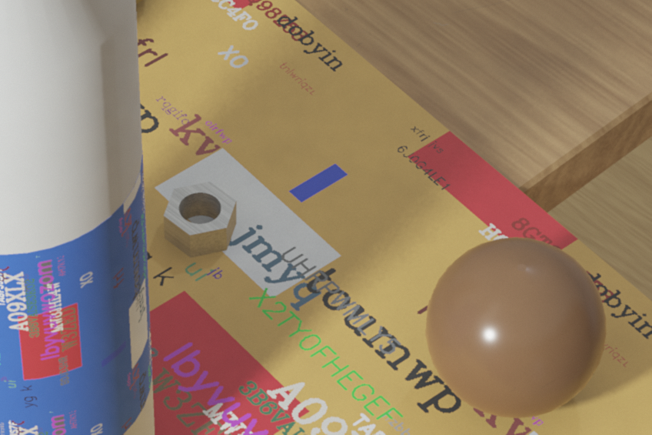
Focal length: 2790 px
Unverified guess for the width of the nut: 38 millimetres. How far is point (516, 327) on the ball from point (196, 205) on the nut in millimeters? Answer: 168
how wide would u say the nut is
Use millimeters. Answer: 28
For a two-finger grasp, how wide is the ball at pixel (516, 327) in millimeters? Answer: 66
